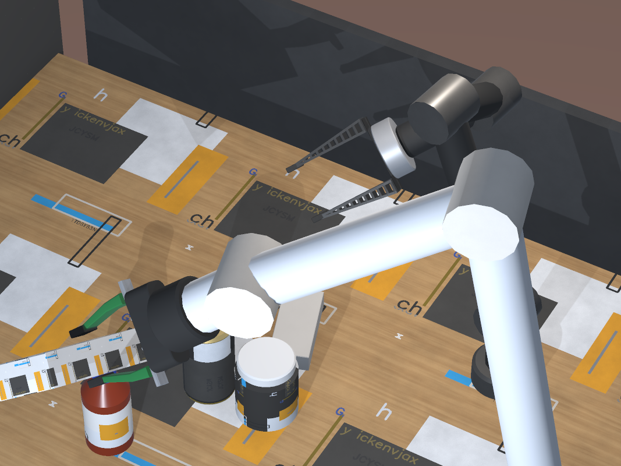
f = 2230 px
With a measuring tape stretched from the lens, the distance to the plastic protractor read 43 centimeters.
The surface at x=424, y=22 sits 441 centimeters from the camera.
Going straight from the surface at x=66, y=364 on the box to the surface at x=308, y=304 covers 55 centimeters.
